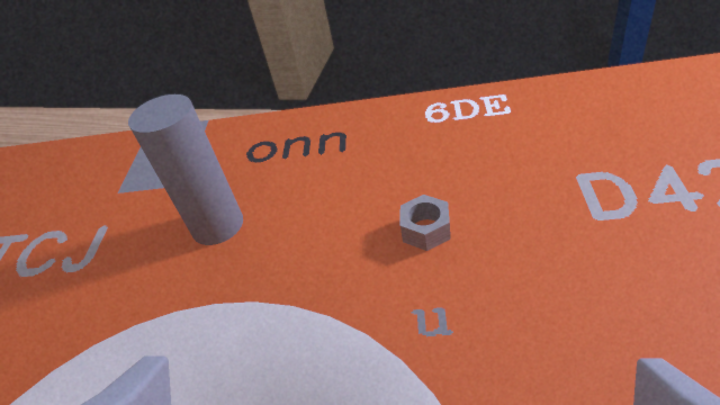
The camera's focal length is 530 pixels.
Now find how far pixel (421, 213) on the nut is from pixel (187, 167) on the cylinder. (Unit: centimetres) Approx. 9.5 centimeters
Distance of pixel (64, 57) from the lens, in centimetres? Approx. 205.8 centimeters
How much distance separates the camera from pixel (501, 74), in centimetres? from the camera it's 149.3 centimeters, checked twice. 149.3 centimeters
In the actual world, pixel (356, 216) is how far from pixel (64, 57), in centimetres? Approx. 224 centimeters
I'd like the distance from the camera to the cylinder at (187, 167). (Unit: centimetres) Approx. 20.3 centimeters
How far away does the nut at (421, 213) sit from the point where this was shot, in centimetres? Approx. 22 centimeters
